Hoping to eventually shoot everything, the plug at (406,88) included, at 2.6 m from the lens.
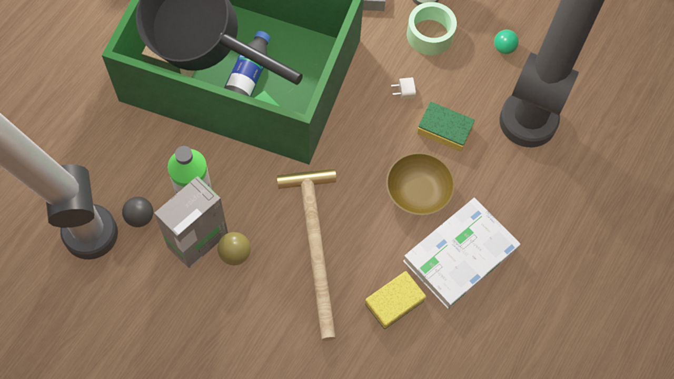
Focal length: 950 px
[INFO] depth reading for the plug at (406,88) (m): 1.87
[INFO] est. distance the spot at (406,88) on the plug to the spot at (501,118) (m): 0.19
